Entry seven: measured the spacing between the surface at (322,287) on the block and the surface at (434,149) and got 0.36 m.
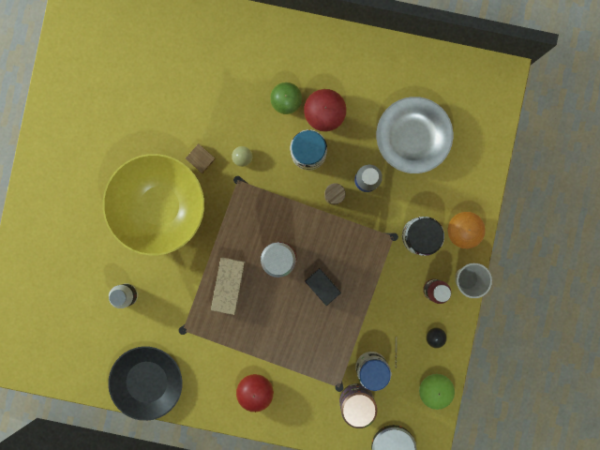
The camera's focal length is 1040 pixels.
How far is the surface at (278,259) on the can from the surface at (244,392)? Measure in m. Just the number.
0.36
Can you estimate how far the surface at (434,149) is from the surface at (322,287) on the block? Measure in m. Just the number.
0.36
